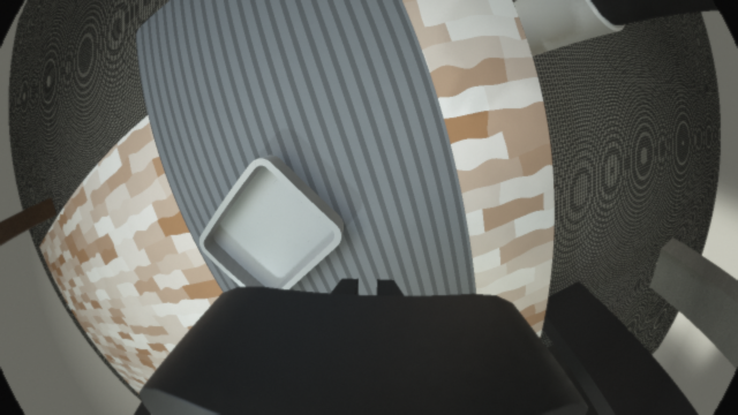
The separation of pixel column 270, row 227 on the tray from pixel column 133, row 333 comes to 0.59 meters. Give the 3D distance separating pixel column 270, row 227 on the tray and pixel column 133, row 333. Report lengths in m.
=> 0.59 meters
